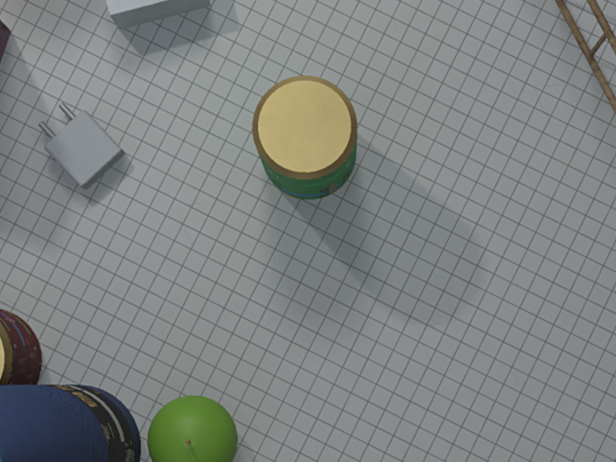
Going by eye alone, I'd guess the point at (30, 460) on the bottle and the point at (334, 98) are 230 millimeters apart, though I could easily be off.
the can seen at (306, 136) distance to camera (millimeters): 1021
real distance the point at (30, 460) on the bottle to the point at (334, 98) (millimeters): 308
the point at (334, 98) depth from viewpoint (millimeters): 1023
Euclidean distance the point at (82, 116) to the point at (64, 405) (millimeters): 284
